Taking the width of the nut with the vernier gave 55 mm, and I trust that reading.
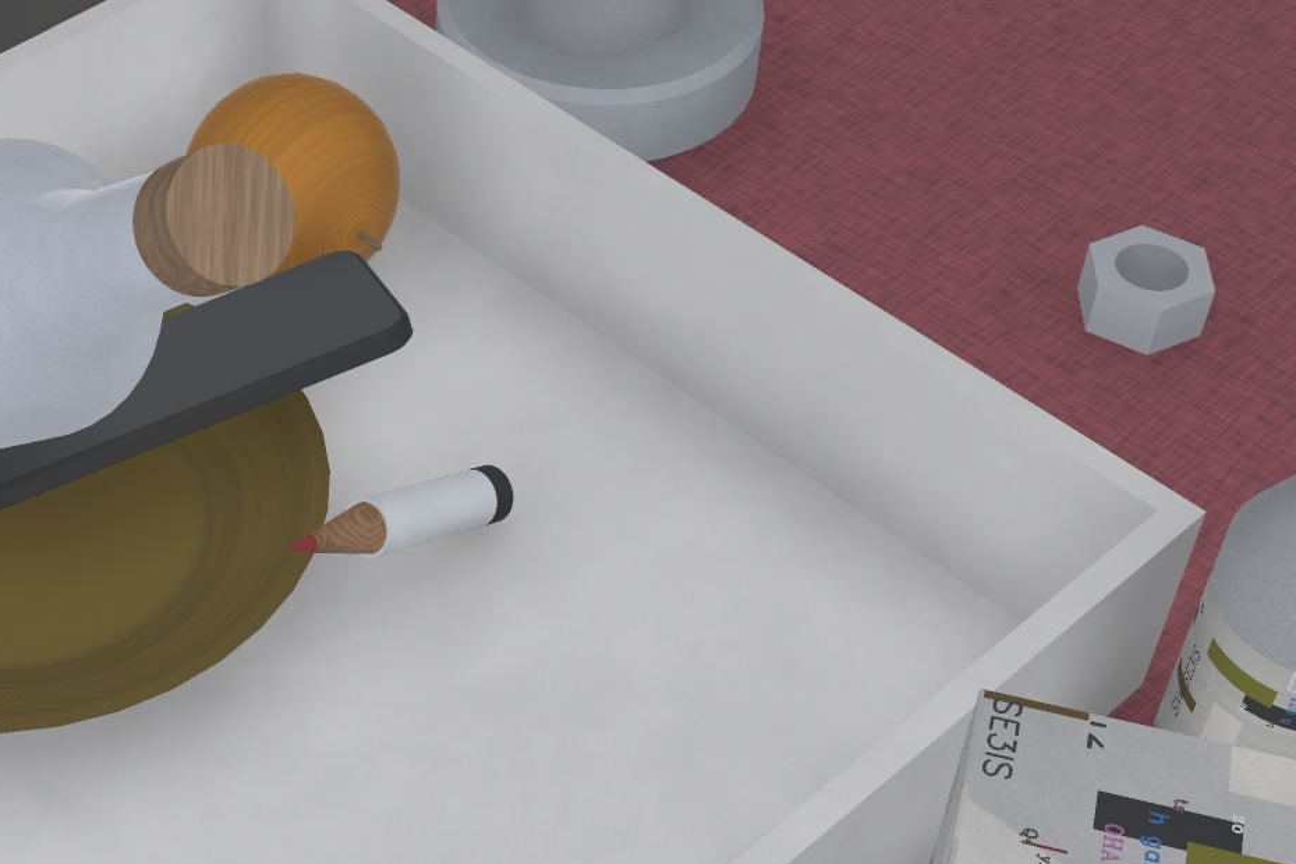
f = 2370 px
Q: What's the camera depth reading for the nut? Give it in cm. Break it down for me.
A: Actual span = 5.5 cm (from the question)
Opposite edges: (1083, 267), (1207, 312)
Apparent span = √((1207 - 1083)² + (312 - 267)²) = 132 px
Depth = focal length · actual span / apparent span = 2370 · 5.5 / 132 = 98.8 cm
